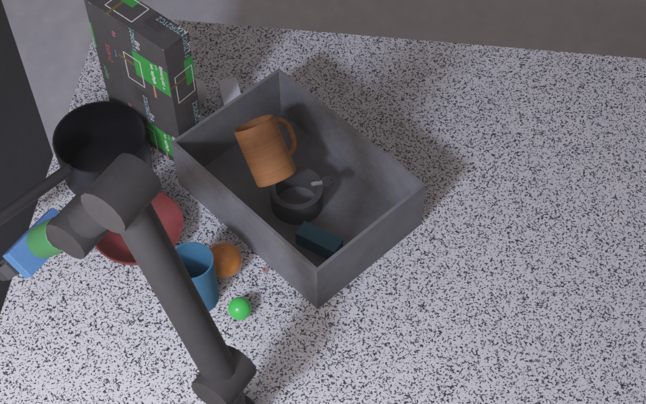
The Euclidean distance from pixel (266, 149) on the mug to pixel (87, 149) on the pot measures 40 cm.
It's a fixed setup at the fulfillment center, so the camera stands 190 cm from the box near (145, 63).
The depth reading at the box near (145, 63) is 190 cm.
